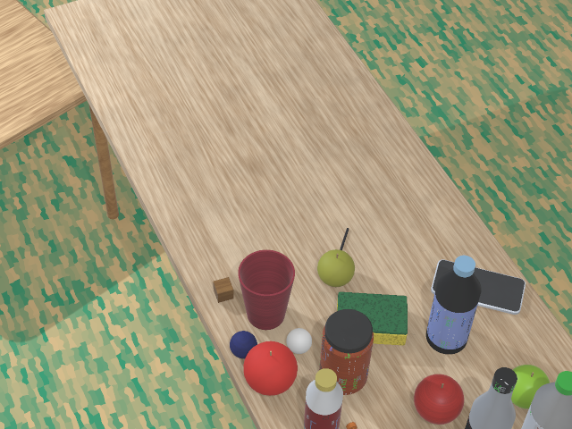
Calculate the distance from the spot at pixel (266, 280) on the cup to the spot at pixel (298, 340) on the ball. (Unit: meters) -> 0.12
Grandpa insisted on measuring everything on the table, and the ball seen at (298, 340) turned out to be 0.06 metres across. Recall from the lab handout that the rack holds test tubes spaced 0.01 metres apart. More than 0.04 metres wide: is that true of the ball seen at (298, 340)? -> Yes.
